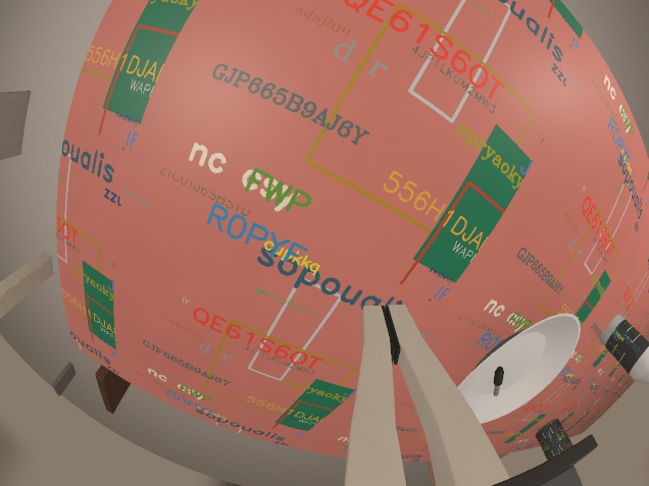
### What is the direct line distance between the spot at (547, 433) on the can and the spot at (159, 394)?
about 28.3 in

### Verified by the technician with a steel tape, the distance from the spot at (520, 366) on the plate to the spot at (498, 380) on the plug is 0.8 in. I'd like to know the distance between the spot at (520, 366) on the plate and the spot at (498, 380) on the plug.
0.8 in

